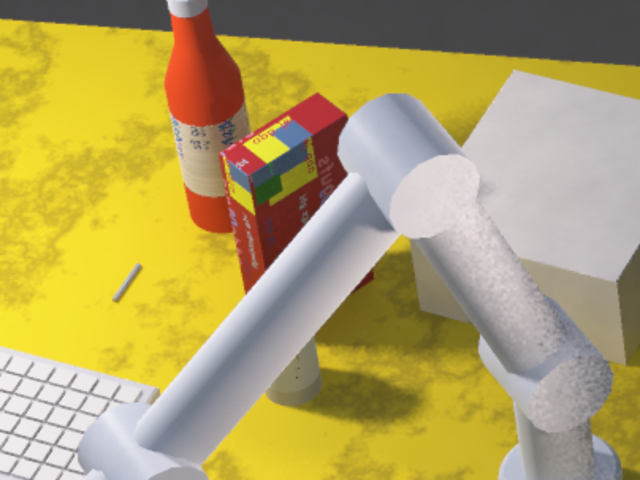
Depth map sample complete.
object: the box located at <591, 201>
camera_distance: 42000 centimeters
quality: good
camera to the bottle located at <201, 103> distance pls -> 354 centimeters
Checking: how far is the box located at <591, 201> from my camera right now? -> 42000 centimeters can't be right. It looks like about 347 centimeters.
